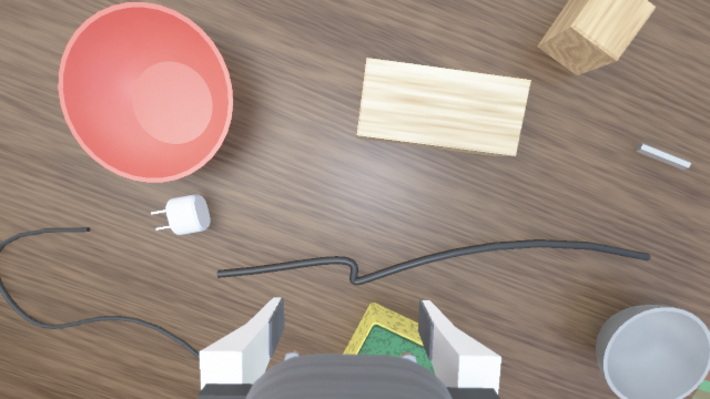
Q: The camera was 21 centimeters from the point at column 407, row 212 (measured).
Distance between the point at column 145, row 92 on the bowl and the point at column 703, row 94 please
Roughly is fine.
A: 36 centimeters
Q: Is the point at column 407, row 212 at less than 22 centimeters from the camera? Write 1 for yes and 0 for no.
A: 1
